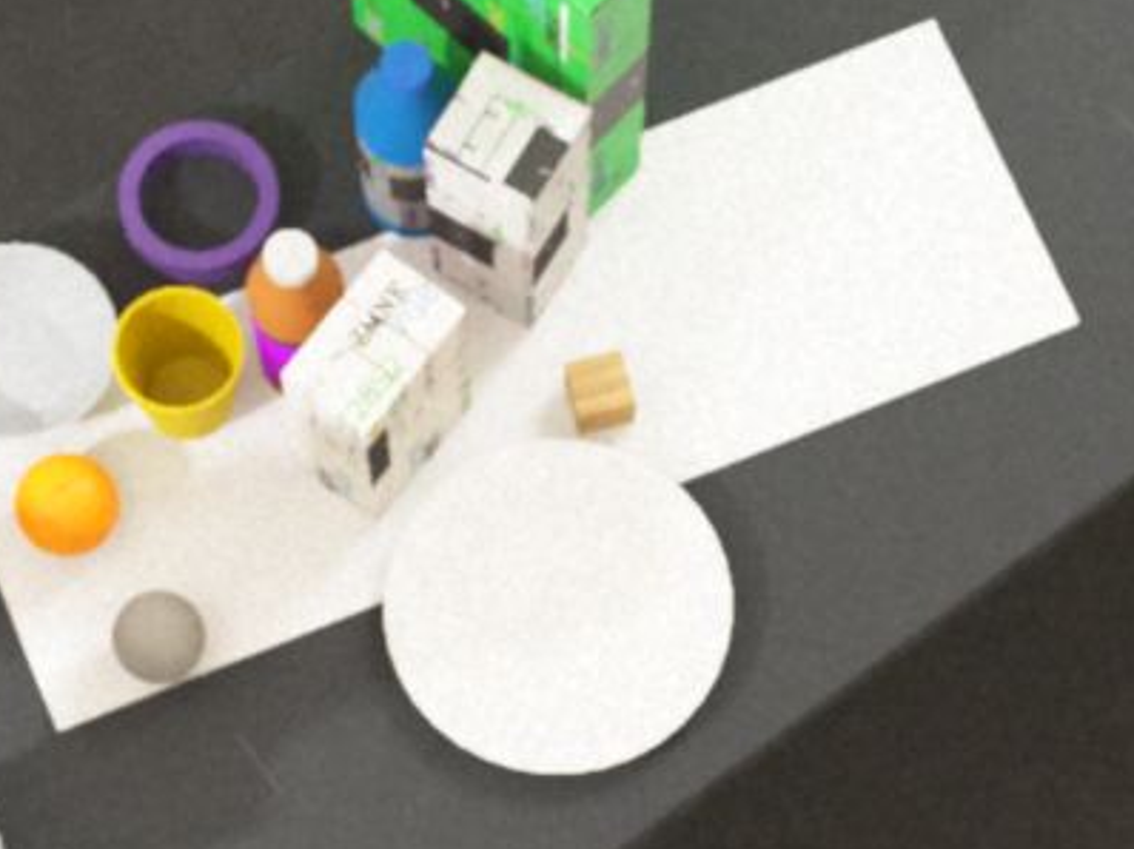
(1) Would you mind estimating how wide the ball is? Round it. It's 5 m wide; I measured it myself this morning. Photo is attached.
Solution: That 5 m doesn't fit this picture. I'd estimate 5 centimetres.
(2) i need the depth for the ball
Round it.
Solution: about 237 centimetres
